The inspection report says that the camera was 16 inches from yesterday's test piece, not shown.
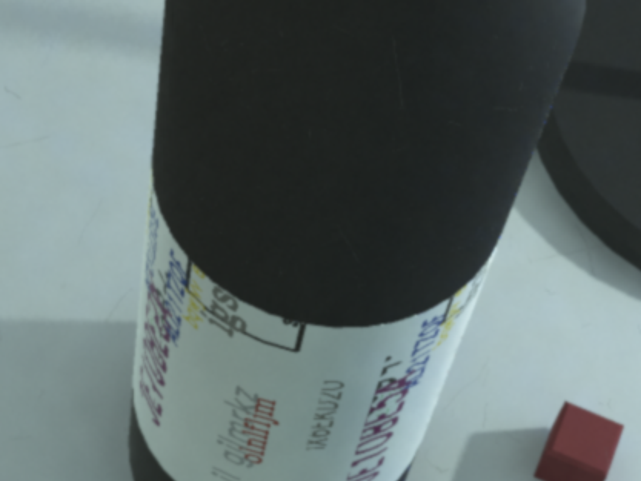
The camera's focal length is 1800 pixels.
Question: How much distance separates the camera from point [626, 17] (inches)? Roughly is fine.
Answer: Approx. 26 inches.

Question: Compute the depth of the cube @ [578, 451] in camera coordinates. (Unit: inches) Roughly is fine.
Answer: Approx. 22 inches.

